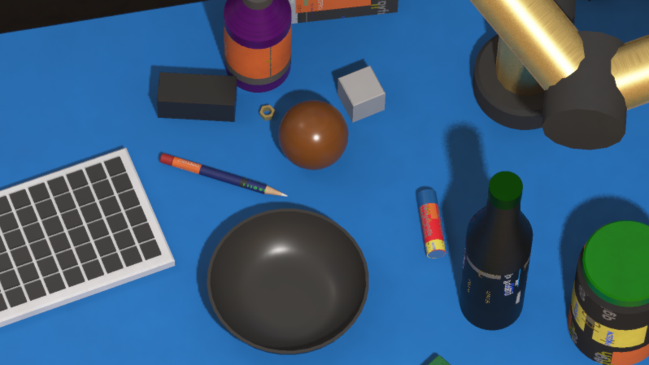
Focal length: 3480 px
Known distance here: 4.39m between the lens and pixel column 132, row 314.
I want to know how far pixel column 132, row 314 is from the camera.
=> 4.39m
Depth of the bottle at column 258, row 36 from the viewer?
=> 4.42m
